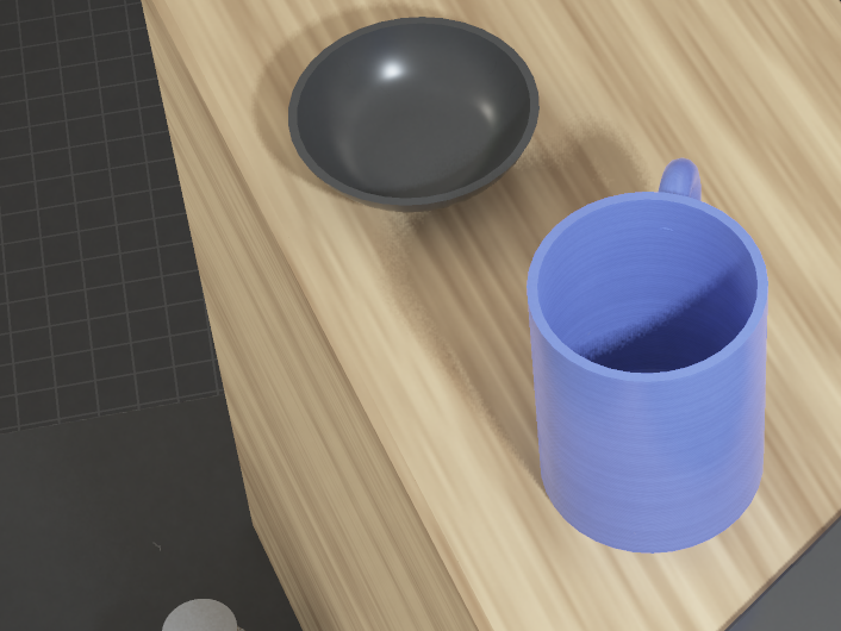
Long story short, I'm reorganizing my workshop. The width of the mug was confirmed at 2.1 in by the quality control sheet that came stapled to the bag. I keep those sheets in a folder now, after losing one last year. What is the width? 2.1 in
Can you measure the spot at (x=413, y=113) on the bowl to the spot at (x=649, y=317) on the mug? 4.3 in
